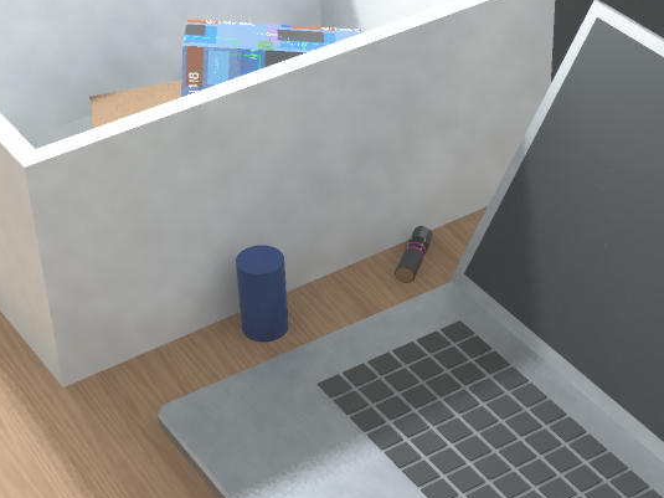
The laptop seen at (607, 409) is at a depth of 1.003 metres.
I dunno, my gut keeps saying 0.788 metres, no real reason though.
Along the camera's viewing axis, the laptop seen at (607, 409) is 1.003 metres out.
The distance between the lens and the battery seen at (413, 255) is 1.138 metres.
